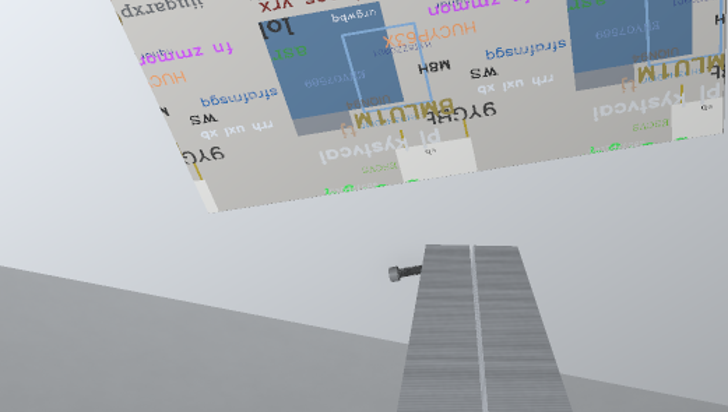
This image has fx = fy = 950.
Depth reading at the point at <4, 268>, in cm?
Roughly 178.2 centimeters
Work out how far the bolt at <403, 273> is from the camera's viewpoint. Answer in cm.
Roughly 59.3 centimeters
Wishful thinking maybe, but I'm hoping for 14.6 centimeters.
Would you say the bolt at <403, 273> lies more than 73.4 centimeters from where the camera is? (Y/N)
N
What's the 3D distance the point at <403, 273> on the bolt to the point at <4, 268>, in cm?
Roughly 136.6 centimeters
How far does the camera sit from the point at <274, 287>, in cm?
Roughly 61.4 centimeters
